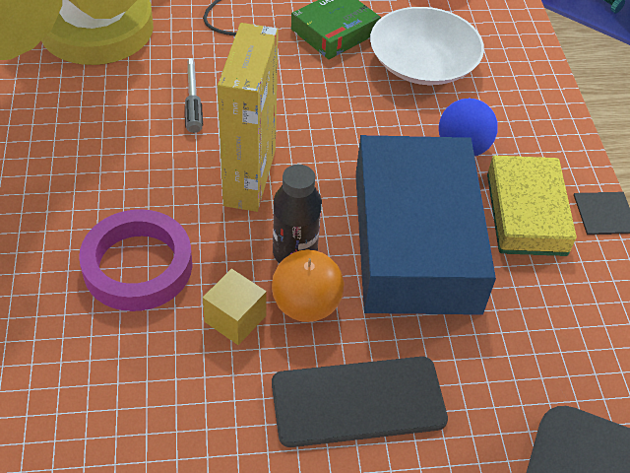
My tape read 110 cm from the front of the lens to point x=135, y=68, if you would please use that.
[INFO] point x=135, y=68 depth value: 110 cm.
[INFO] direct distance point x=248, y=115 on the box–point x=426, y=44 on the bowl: 38.5 cm.
